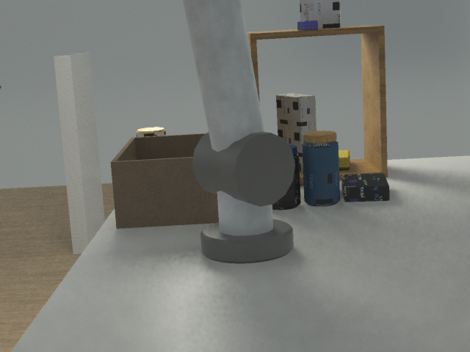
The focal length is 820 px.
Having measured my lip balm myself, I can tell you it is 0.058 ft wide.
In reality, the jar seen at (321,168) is 0.2 ft wide.
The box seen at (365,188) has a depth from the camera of 5.1 ft.
